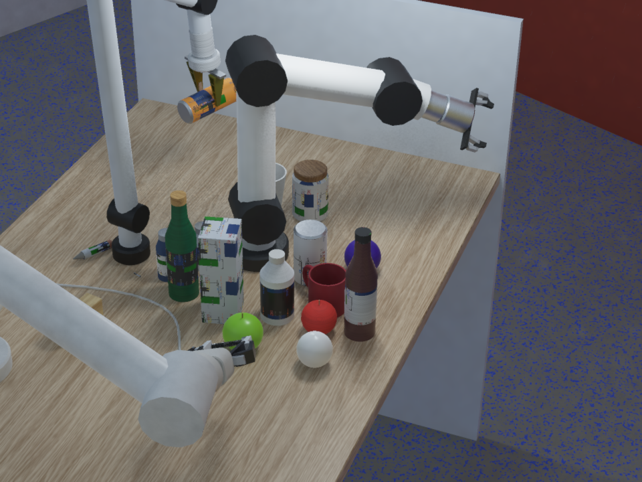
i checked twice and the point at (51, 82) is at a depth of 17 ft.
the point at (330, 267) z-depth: 9 ft
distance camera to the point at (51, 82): 17 ft
